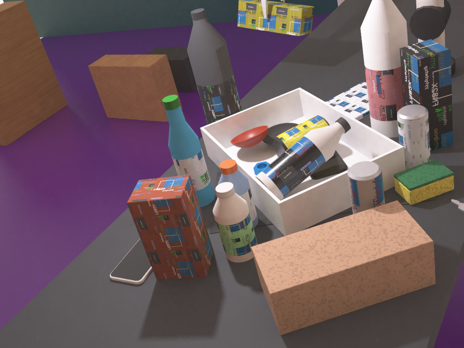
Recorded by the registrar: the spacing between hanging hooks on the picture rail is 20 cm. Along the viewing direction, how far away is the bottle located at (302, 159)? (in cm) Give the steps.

True span ≈ 20.3 cm
Opposite edges: (267, 188), (346, 121)
Apparent span = √((346 - 267)² + (188 - 121)²) = 104 px
Focal length ≈ 570 px
Depth = focal length · true span / apparent span = 570 · 20.3 / 104 = 111.3 cm
